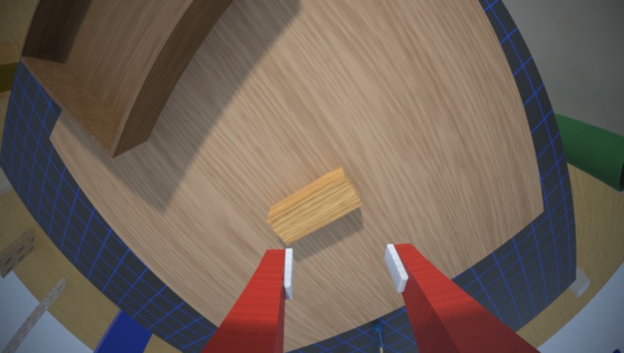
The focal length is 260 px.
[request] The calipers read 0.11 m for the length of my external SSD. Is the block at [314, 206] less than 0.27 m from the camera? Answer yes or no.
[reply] yes
